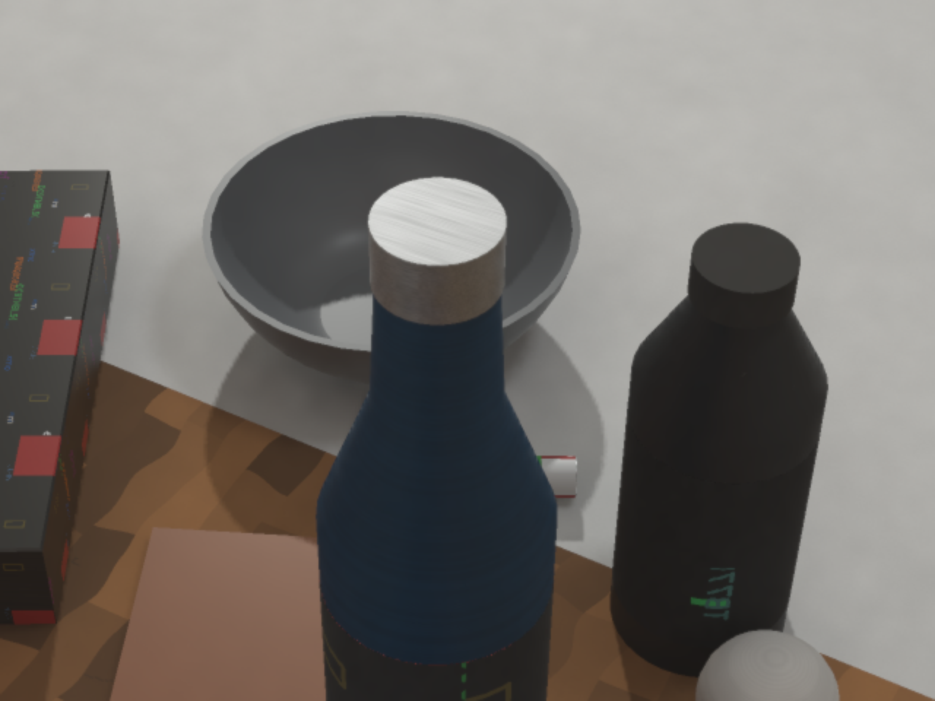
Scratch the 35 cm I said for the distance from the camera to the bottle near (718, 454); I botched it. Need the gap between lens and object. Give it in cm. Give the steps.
Physical span ≈ 5.5 cm
Opposite edges: (625, 433), (813, 466)
Span in pixels = √((813 − 625)² + (466 − 433)²) = 191 px
Focal length ≈ 2020 px
Distance from the camera = focal length × physical span / span in pixels = 2020 × 5.5 / 191 = 58.2 cm
